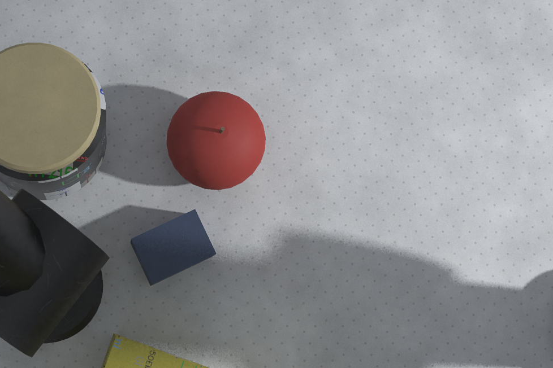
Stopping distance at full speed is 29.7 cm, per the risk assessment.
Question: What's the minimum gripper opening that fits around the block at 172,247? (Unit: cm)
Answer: ~3.5 cm

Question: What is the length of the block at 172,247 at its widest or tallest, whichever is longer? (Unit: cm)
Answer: ~5 cm

